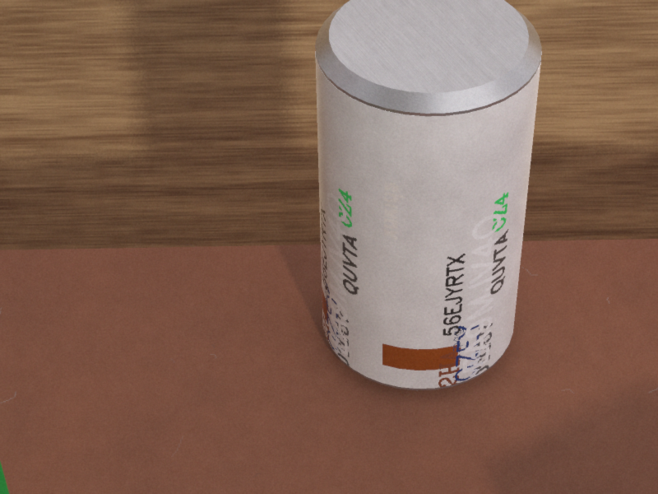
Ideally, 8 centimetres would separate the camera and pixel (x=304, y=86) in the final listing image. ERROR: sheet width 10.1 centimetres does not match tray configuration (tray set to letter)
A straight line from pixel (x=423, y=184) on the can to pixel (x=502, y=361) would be 9.9 centimetres long.
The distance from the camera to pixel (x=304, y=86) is 79.4 centimetres.
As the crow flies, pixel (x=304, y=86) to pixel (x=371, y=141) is 39.7 centimetres.
